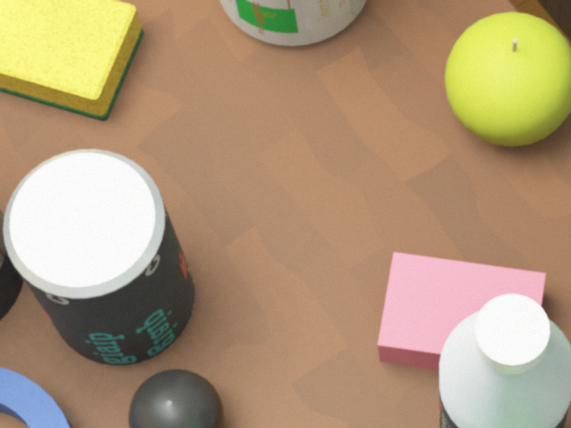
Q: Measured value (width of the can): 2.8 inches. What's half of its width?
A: 1.4 inches
